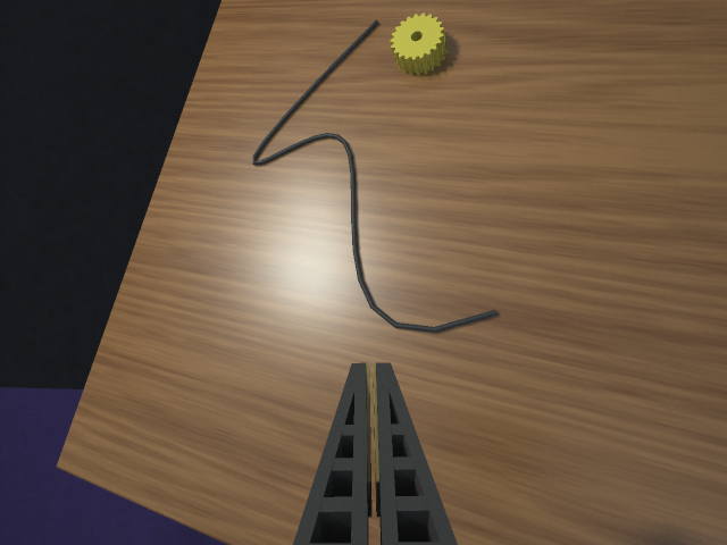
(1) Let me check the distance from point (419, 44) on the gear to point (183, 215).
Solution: 24.2 centimeters.
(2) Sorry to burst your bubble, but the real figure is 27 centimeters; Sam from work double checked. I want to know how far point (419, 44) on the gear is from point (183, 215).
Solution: 27 centimeters.
